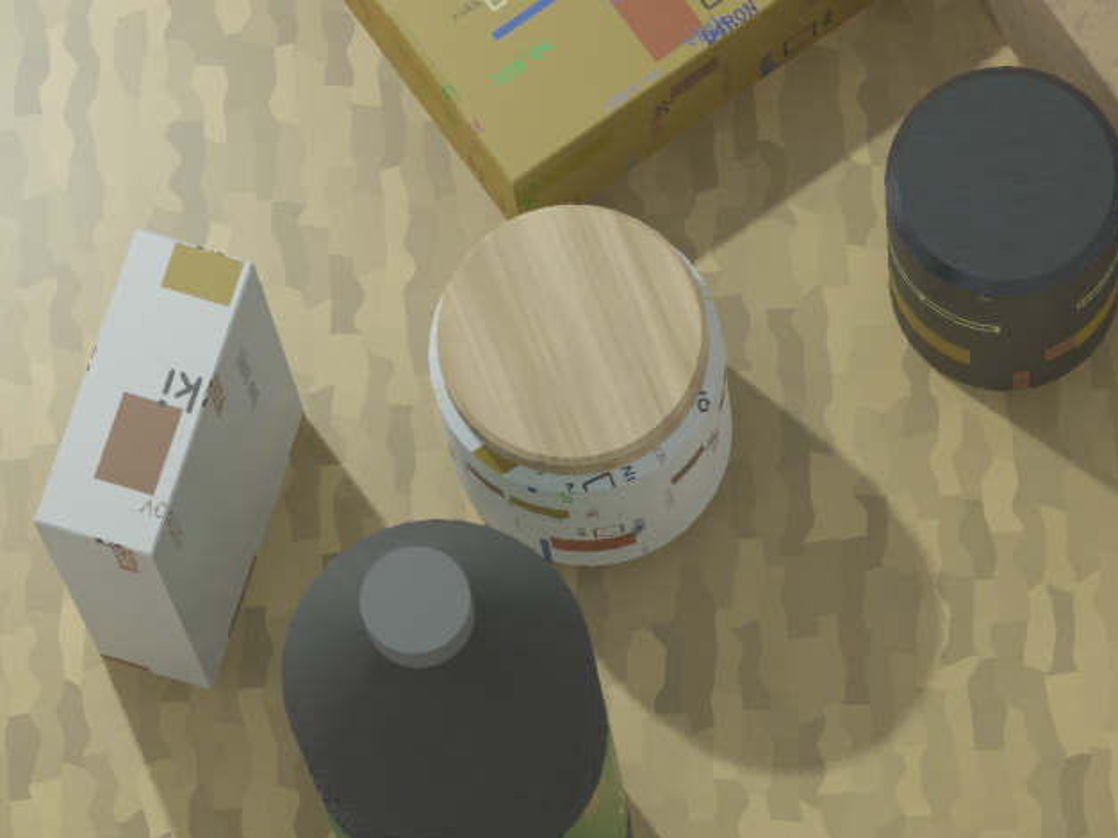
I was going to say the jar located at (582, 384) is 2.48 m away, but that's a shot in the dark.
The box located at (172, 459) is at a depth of 2.06 m.
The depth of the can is 2.13 m.
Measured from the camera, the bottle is 1.94 m away.
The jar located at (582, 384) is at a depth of 2.12 m.
